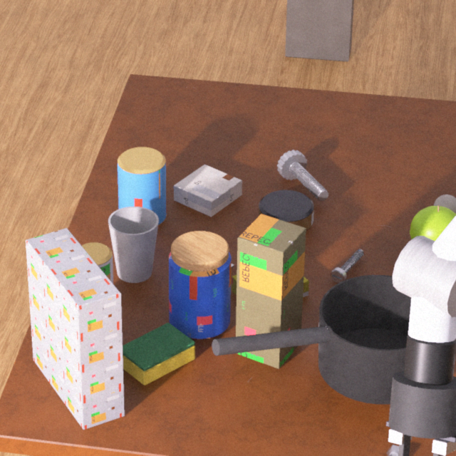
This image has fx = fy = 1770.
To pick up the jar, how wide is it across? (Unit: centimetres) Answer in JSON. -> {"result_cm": 9}
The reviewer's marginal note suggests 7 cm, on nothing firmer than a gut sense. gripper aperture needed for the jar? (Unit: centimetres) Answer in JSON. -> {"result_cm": 9}
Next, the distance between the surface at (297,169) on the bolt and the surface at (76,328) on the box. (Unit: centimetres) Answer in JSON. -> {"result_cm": 68}
